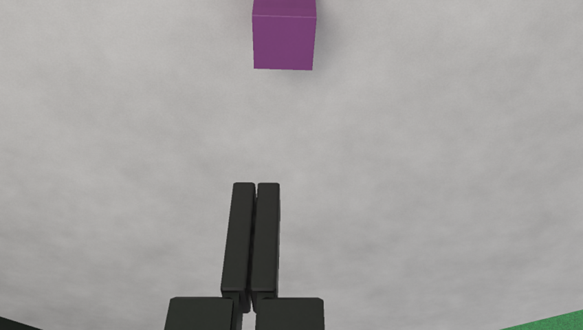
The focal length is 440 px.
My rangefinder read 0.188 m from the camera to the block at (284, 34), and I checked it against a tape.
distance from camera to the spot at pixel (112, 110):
0.256 m.
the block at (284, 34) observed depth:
0.188 m.
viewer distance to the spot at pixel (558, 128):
0.266 m.
